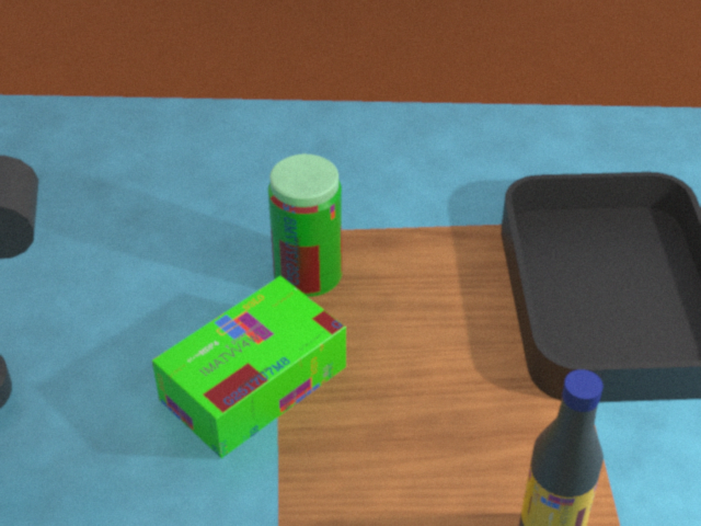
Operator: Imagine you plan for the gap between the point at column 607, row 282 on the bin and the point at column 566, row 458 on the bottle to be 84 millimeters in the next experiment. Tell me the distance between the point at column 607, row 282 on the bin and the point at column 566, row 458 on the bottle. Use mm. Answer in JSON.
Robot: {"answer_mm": 408}
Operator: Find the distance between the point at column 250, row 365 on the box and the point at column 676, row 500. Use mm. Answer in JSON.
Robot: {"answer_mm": 438}
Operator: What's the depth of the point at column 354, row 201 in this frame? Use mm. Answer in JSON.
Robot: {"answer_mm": 1421}
